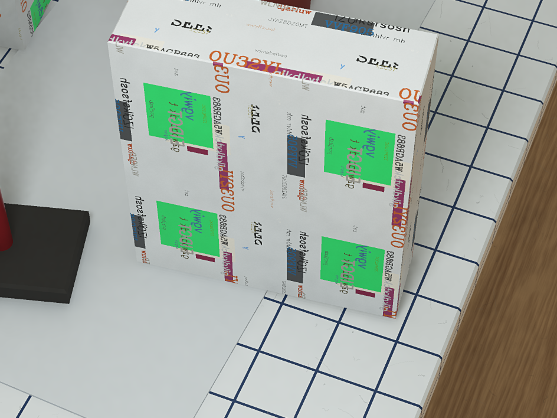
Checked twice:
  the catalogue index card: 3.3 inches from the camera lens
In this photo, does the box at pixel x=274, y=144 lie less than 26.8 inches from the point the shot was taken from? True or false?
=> false
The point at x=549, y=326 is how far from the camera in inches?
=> Approximately 68.9 inches.
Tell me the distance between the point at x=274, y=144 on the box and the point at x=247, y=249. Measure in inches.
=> Approximately 4.1 inches.
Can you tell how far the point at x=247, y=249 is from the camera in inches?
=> About 34.9 inches from the camera.
